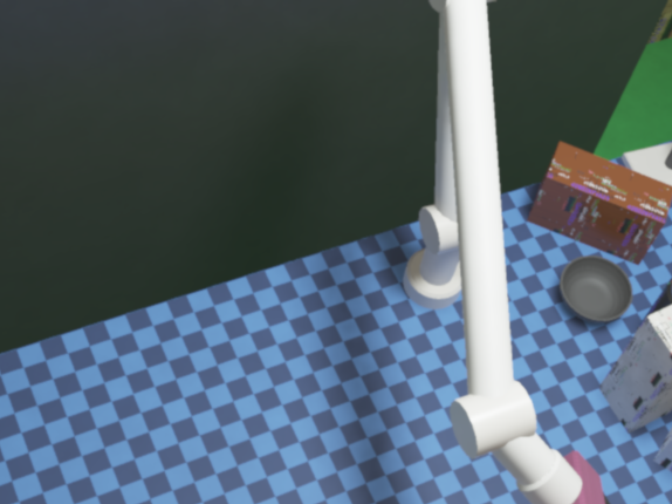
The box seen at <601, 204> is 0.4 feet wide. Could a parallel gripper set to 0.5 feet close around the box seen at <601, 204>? yes
